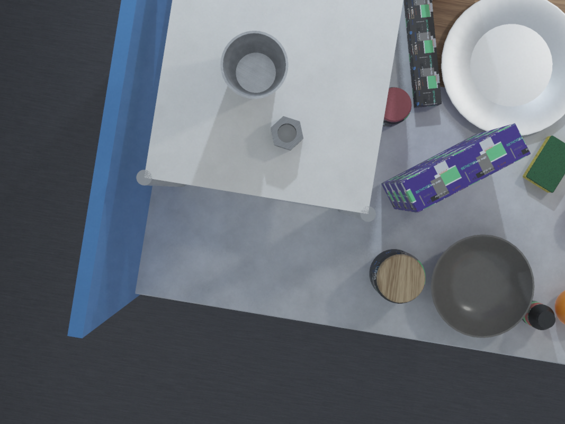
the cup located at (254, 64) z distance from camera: 1.2 m
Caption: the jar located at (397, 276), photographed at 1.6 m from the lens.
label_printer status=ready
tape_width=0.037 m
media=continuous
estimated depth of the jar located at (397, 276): 1.6 m
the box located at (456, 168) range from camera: 1.4 m
